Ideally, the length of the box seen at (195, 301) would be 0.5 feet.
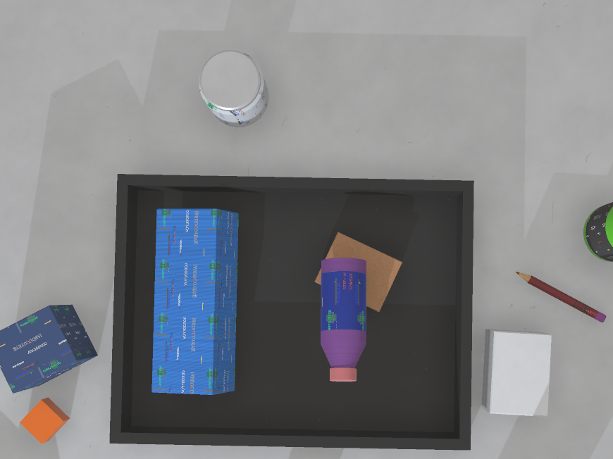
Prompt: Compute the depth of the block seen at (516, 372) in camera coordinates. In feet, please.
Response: 4.7 feet.

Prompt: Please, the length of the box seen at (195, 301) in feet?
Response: 0.7 feet.

